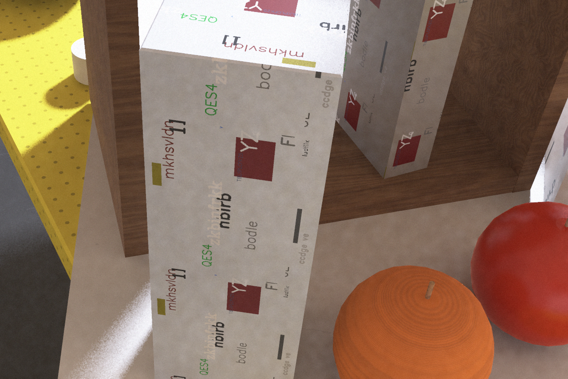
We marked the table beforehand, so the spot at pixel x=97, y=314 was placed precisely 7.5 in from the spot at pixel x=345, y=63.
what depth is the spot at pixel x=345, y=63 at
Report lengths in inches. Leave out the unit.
16.8
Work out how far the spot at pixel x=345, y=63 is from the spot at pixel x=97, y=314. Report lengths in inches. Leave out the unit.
7.5
